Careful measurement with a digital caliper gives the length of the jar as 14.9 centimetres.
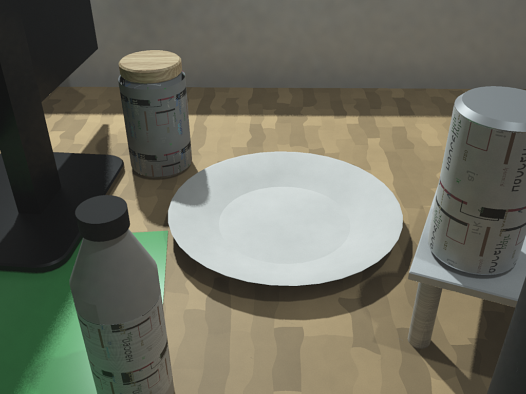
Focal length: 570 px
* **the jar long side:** 14.9 centimetres
